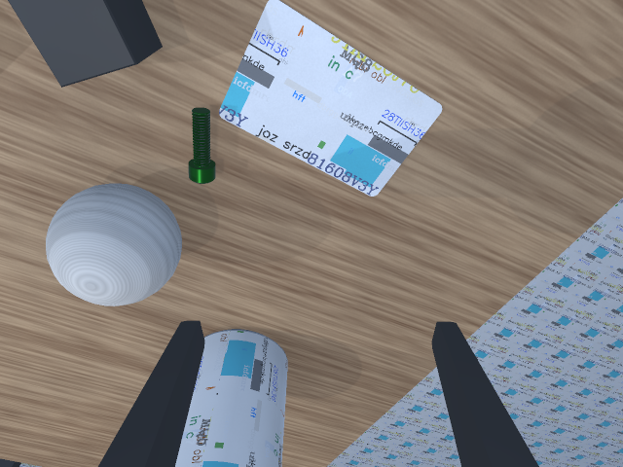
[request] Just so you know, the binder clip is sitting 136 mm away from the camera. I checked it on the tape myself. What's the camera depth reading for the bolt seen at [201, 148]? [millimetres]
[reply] 181
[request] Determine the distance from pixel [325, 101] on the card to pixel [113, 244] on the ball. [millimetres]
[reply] 107
